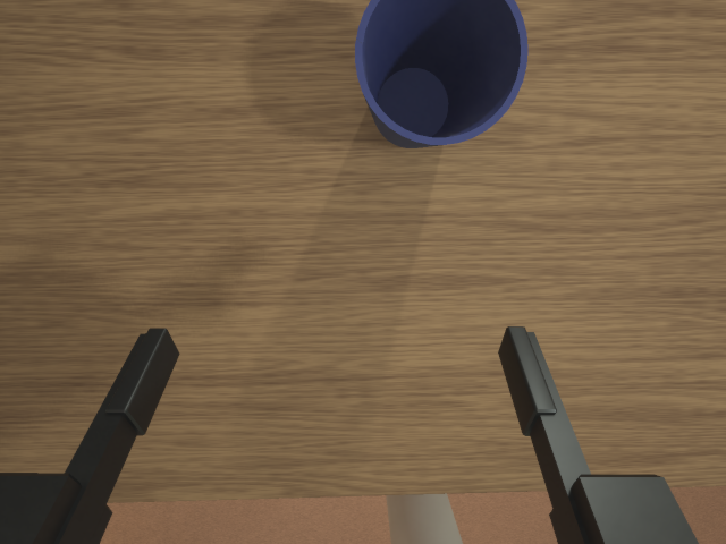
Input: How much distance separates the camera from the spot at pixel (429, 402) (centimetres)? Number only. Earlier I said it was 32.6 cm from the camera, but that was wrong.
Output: 28
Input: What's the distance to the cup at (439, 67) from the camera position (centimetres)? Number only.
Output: 23.2
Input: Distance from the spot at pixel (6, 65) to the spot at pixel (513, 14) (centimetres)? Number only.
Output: 28.5
